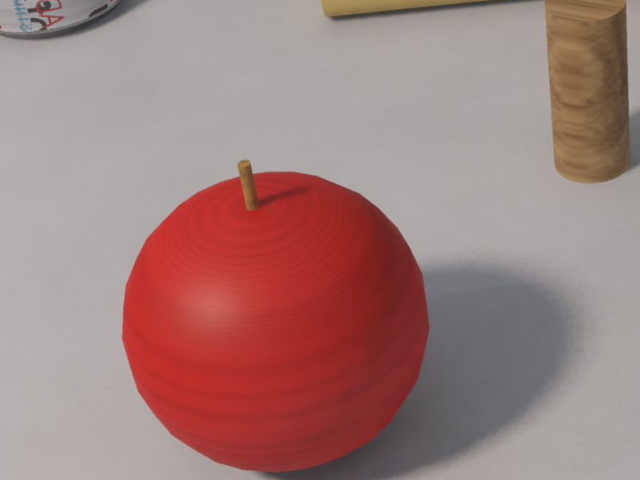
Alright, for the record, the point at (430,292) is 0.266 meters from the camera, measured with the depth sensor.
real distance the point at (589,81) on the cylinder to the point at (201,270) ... 0.092 meters
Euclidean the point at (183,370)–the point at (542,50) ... 0.141 meters
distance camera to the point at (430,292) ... 0.266 meters
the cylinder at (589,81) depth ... 0.272 meters
